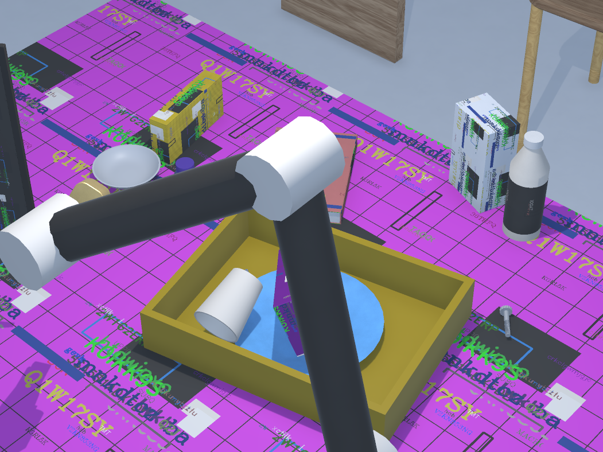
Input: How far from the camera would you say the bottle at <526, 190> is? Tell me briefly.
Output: Somewhere near 2.12 metres.
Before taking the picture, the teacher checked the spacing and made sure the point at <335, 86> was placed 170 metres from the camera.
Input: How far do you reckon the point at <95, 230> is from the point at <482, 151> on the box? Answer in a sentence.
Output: I'd say 0.83 metres.
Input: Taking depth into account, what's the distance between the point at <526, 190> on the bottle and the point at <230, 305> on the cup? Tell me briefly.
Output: About 0.51 metres.
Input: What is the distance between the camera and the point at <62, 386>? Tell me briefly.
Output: 1.96 metres from the camera.
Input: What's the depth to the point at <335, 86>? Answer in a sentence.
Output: It looks closer to 3.59 metres, so I'd double-check that 170 metres.
